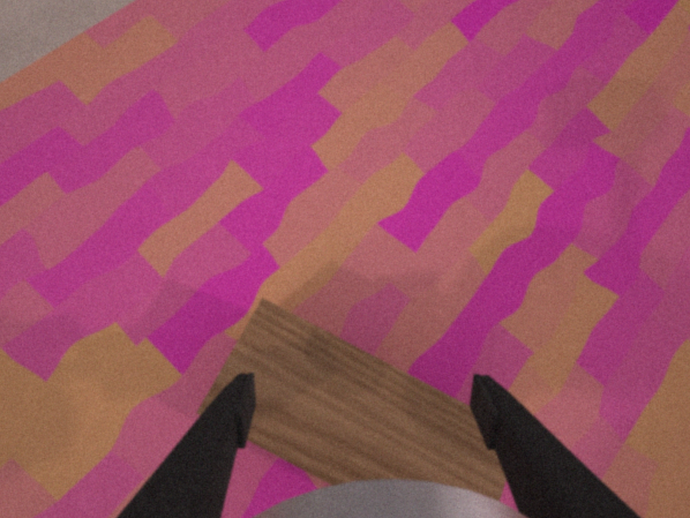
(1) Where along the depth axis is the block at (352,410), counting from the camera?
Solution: 0.193 meters
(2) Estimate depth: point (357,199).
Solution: 0.279 meters
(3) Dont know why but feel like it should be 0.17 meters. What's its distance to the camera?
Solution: 0.279 meters
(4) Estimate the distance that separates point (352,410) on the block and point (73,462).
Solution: 0.14 meters
